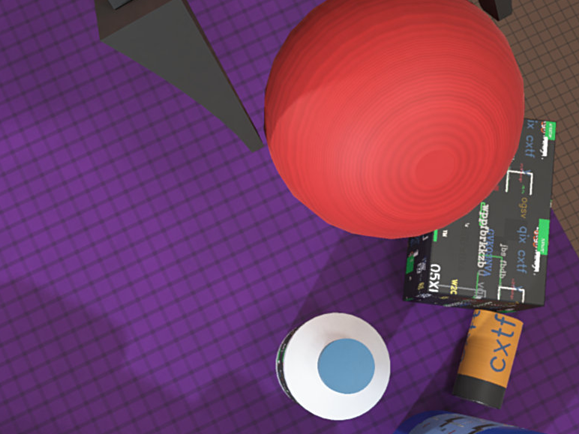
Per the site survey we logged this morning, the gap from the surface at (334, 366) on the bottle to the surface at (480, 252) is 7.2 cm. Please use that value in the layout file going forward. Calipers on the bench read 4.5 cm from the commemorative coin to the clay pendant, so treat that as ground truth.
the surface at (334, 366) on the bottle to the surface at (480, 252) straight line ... 7.2 cm
